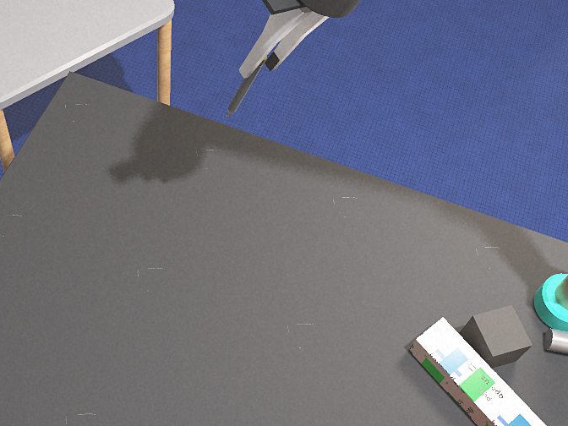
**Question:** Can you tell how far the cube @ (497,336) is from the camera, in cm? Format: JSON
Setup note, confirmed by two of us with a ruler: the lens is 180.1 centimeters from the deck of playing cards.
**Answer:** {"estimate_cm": 100.2}

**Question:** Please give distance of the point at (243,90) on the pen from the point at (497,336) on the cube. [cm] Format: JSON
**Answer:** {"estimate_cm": 43.2}

